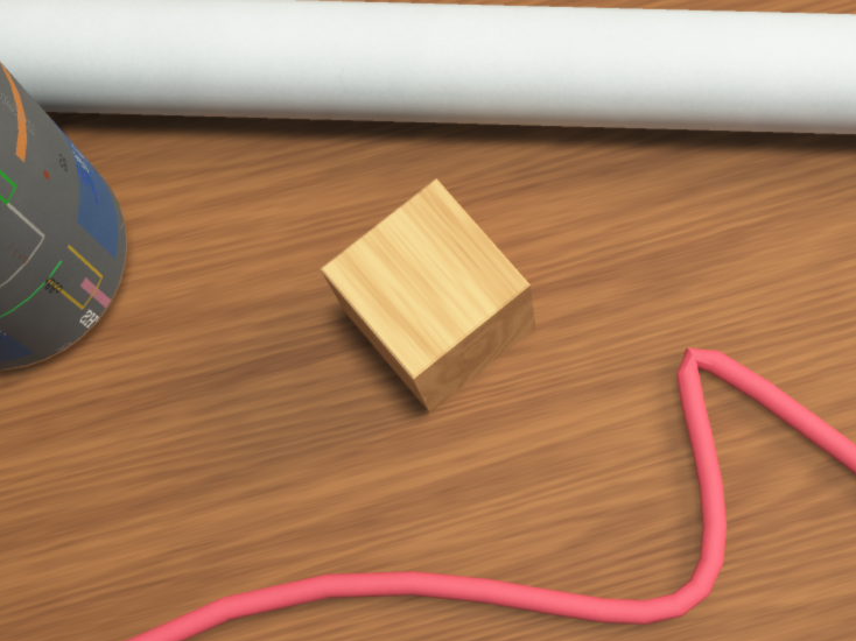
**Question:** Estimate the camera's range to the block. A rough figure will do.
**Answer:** around 10 inches

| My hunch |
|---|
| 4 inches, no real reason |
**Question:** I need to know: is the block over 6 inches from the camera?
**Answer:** yes

